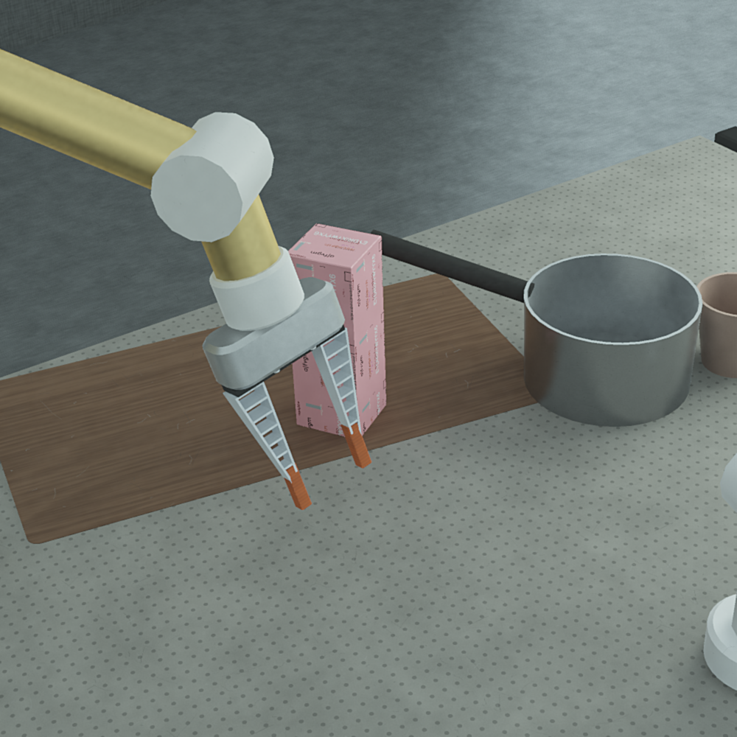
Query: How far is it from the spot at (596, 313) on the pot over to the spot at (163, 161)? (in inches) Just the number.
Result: 25
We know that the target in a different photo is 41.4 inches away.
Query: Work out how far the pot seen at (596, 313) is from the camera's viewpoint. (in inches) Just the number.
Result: 57.6
